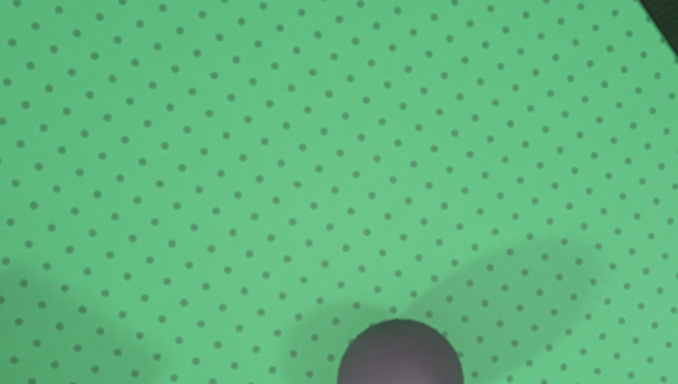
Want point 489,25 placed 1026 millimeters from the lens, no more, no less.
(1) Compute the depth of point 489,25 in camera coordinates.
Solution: around 298 millimeters
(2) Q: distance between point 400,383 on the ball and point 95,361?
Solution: around 110 millimeters
